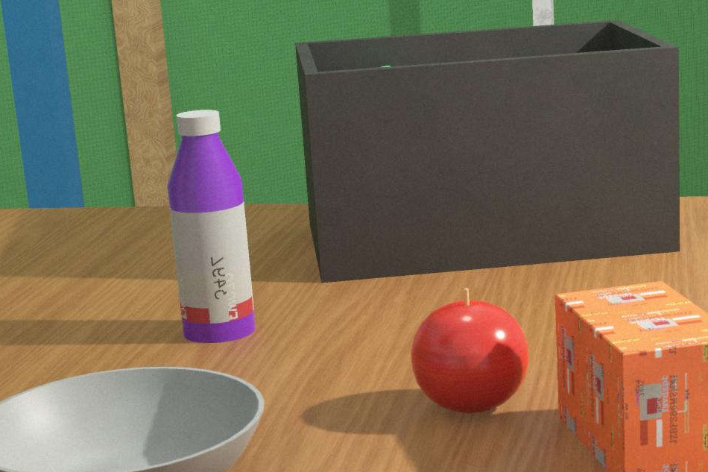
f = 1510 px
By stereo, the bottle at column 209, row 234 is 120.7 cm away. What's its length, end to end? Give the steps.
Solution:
Depth = 120.7 cm (your figure)
Opposite edges: (196, 110), (220, 341)
Span in pixels = √((220 − 196)² + (341 − 110)²) = 232 px
True span = depth × span in pixels / focal length = 120.7 × 232 / 1510 = 18.5 cm
